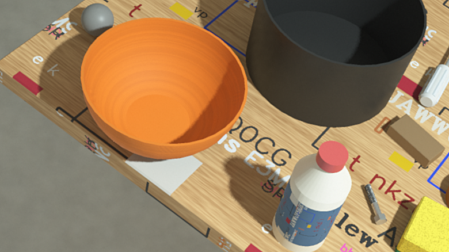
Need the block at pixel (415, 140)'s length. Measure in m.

0.067

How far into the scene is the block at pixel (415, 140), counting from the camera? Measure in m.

1.08

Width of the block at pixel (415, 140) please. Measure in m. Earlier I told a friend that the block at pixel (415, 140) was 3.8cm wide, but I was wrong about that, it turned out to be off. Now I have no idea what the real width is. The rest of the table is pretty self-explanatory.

0.035

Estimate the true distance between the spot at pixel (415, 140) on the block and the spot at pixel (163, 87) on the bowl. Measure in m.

0.308

